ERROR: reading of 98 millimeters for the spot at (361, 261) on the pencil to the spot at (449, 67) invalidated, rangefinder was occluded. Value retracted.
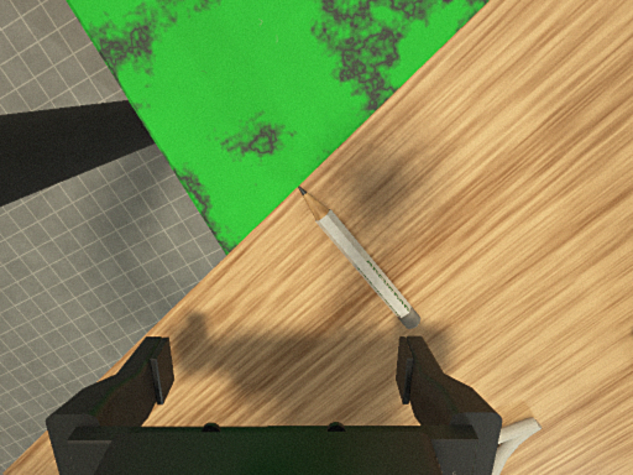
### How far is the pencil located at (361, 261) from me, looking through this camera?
183 millimeters

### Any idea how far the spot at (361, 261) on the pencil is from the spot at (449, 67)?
85 millimeters

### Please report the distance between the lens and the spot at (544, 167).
177 millimeters

